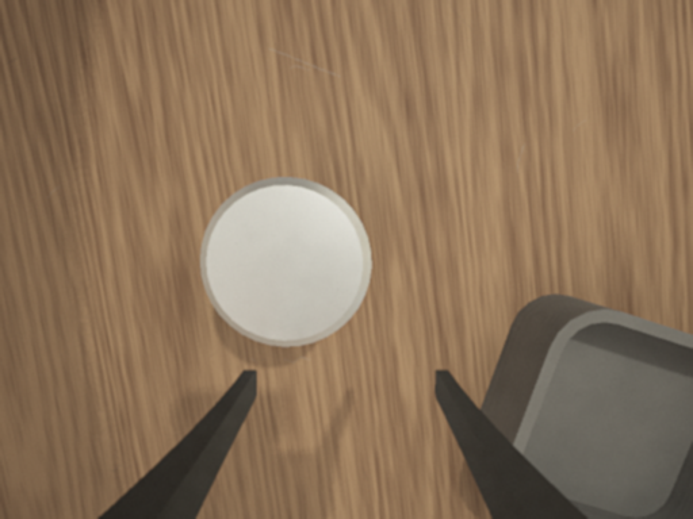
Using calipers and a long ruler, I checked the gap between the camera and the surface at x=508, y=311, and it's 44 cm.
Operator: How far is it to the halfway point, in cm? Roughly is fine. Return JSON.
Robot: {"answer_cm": 22}
